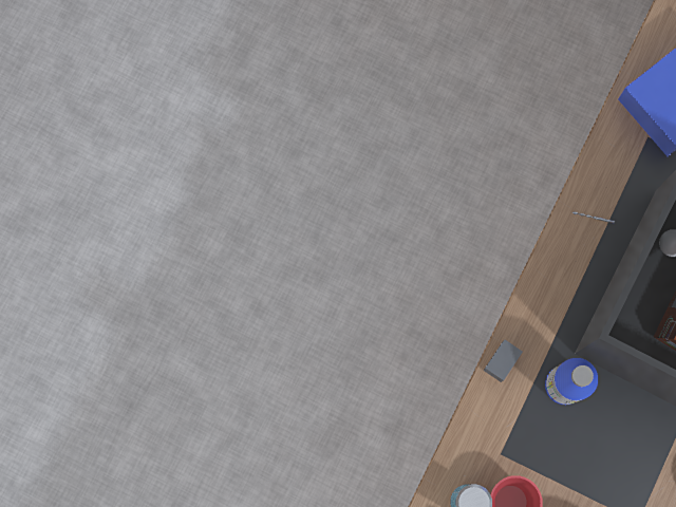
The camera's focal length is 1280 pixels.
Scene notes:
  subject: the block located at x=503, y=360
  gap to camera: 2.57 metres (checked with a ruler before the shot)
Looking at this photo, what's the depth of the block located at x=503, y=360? 2.57 metres
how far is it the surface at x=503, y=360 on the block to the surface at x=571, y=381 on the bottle 0.19 metres
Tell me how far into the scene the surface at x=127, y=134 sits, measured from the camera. 3.84 metres
